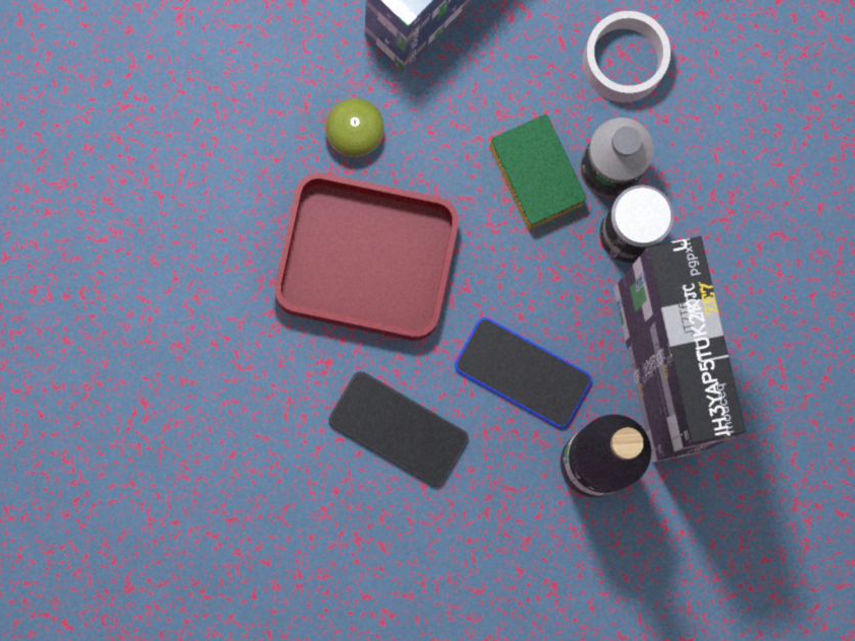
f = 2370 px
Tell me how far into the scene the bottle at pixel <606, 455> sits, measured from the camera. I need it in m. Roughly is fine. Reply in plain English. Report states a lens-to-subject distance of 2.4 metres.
It's 2.4 metres away.

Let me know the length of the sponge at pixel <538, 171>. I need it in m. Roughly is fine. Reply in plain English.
It's 0.1 metres long.

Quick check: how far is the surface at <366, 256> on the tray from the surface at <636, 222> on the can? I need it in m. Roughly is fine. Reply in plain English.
Straight line: 0.3 metres.

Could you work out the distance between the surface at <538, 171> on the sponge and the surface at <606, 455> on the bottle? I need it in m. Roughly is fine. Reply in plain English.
0.4 metres

